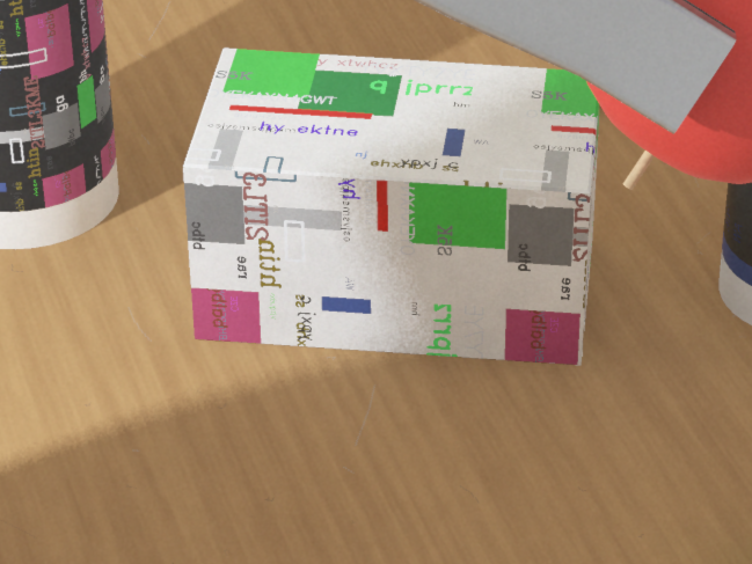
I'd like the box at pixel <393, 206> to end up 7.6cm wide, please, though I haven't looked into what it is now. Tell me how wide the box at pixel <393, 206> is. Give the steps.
Distance ~ 73.3 cm
Opposite edges: (184, 191), (592, 218)
Span in the image = sqrt((592 - 184)**2 + (218 - 191)**2) = 409 px
Focal length ~ 2430 px
Physical span = distance * span in the image / focal length = 73.3 * 409 / 2430 = 12.3 cm
